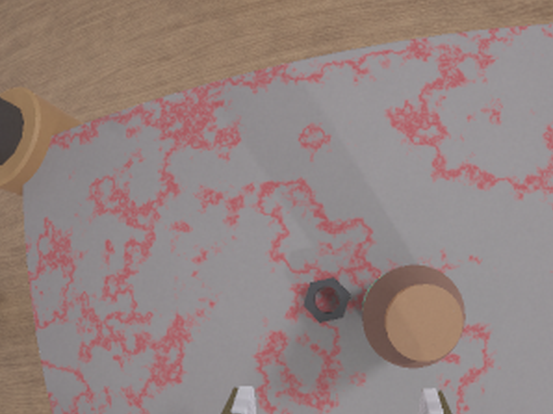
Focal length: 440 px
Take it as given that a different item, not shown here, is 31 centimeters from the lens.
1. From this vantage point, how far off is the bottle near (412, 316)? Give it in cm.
15.9 centimeters
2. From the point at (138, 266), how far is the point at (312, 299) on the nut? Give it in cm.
13 centimeters
